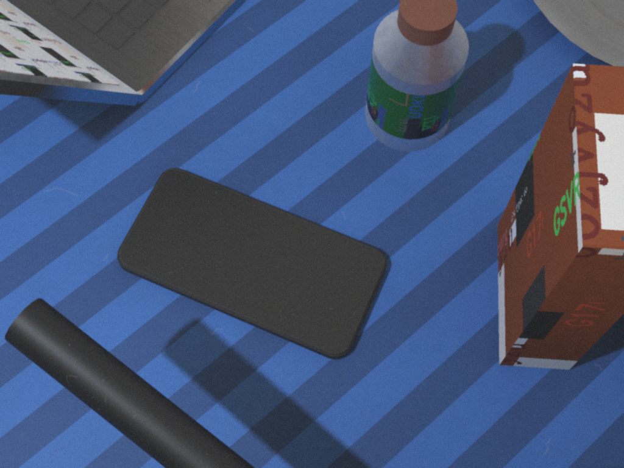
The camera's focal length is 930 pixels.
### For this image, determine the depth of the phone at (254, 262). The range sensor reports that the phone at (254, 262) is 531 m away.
Roughly 531 mm. The 531 m figure must have the wrong number or unit.

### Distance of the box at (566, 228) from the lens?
~389 mm.

